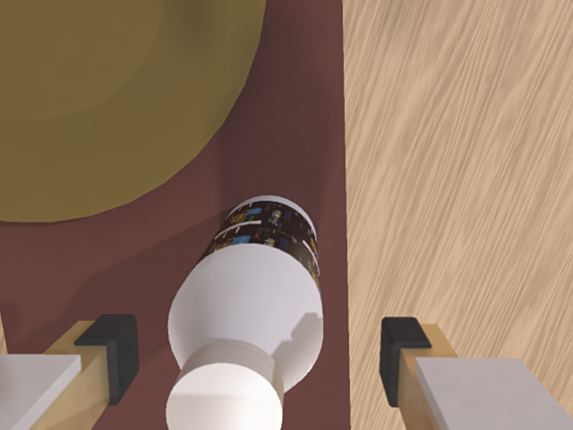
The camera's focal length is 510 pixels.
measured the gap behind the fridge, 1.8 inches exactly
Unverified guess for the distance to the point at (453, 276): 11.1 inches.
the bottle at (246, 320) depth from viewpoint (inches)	6
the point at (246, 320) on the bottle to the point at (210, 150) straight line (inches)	5.8
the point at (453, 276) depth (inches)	11.5
